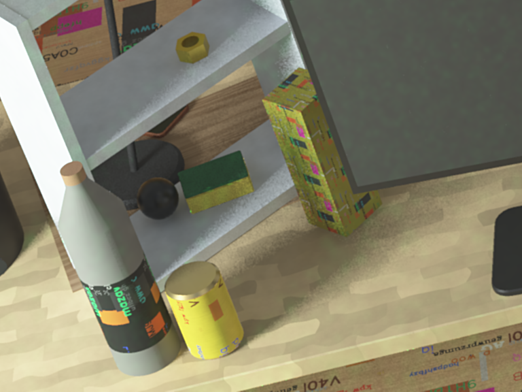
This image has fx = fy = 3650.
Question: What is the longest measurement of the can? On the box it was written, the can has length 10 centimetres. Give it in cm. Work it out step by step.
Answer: Actual size = 10.0 cm, as given
No estimate is needed, so the answer is 10.0 cm.
